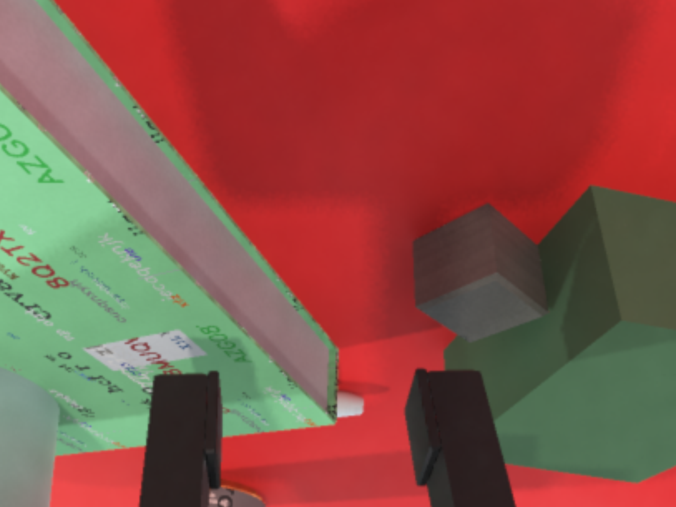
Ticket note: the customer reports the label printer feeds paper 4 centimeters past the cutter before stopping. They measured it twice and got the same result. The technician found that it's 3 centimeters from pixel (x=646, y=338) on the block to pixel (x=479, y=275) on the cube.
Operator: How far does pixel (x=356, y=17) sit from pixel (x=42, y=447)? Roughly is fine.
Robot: 12 centimeters
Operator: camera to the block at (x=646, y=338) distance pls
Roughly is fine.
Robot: 12 centimeters
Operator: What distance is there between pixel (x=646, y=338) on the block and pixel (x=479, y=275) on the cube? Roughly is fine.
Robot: 3 centimeters
